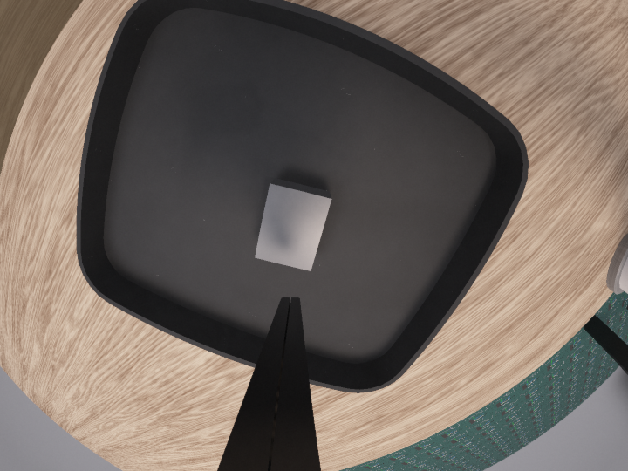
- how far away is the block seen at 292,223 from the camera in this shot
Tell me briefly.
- About 16.3 centimeters from the camera.
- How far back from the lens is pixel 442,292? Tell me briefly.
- Around 19 centimeters.
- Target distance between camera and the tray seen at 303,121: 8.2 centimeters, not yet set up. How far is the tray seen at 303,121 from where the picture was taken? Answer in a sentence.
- The depth is 16.1 centimeters.
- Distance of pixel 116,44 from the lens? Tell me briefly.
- Somewhere near 10.8 centimeters.
